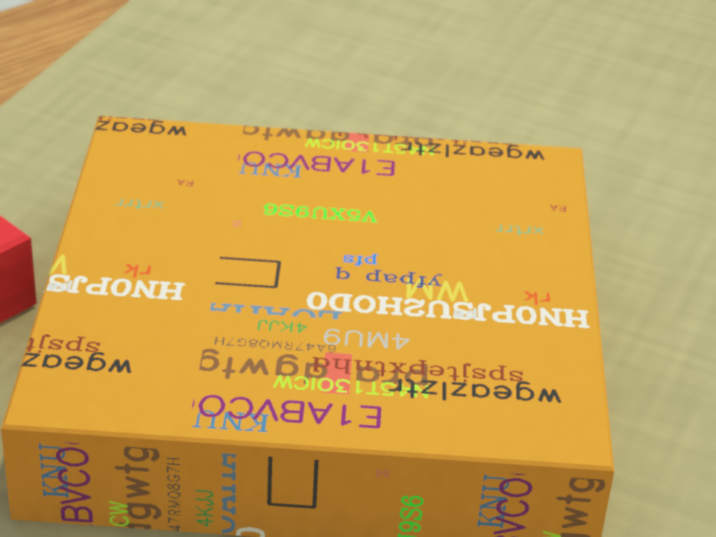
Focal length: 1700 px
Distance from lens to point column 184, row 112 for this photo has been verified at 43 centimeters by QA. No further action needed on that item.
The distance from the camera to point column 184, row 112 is 43 centimeters.
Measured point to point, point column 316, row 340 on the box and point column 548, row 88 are 14.9 centimeters apart.
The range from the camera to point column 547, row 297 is 33.9 centimeters.
